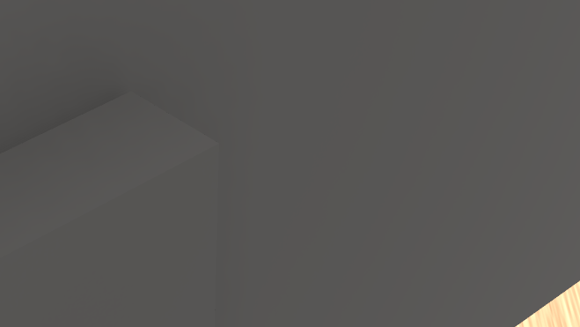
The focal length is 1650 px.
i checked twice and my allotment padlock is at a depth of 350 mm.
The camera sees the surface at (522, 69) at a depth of 440 mm.
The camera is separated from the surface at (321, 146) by 385 mm.
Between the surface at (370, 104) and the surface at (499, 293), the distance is 117 mm.
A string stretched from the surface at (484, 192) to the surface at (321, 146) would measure 83 mm.
